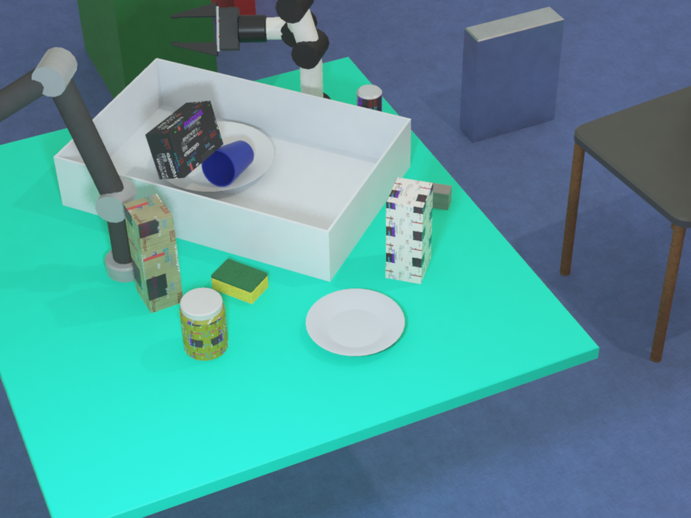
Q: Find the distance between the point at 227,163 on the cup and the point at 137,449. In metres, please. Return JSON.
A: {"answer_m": 0.78}
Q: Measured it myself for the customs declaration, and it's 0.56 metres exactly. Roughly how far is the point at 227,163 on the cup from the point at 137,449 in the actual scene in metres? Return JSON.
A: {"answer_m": 0.56}
